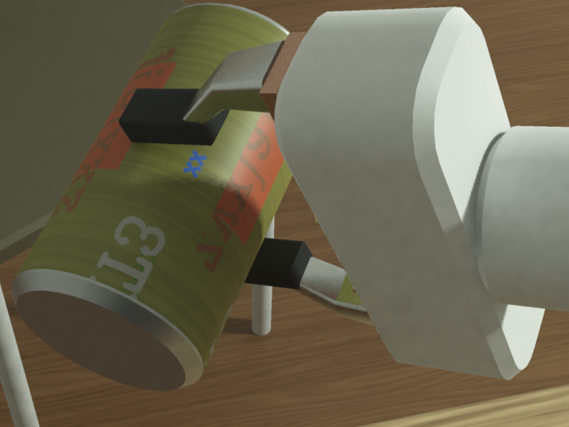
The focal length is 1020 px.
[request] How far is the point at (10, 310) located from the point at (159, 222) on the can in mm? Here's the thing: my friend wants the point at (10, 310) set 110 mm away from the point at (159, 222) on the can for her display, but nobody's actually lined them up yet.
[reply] around 1264 mm
